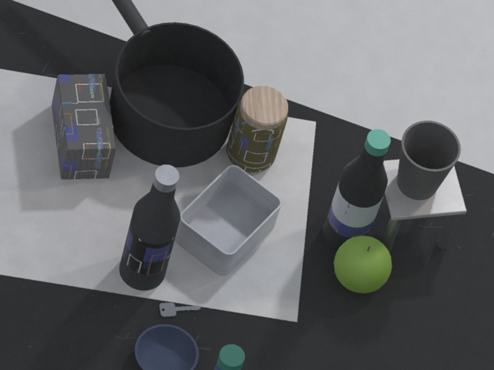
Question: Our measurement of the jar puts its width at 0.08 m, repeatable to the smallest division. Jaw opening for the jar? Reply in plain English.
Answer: According to the information above, 0.08 m.

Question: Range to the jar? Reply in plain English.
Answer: It's 5.16 m away.

